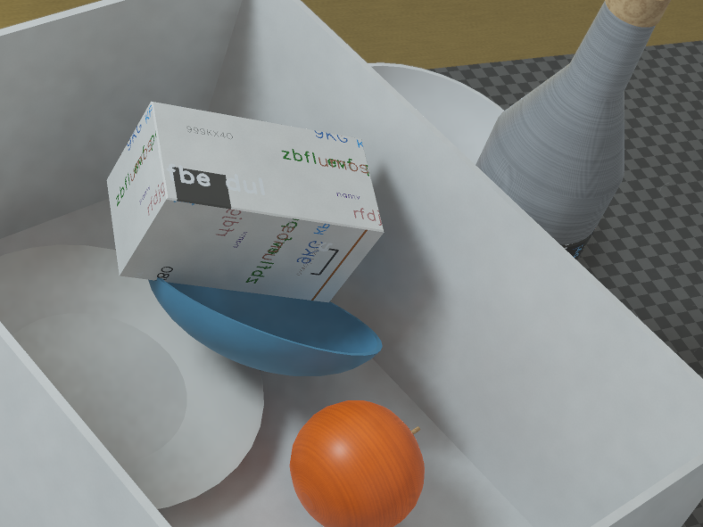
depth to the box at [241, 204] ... 87 centimeters.
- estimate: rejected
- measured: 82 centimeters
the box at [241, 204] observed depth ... 82 centimeters.
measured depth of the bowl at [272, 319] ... 94 centimeters.
